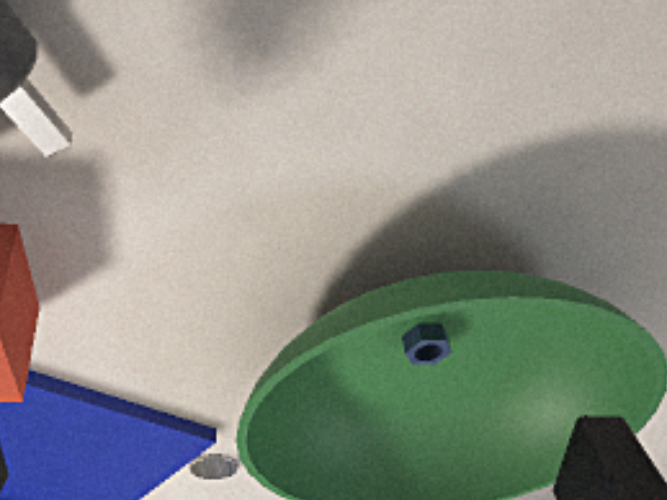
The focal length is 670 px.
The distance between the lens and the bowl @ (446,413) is 24.5 cm.
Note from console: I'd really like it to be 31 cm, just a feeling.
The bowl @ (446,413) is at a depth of 24.5 cm.
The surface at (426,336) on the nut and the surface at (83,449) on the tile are 13.5 cm apart.
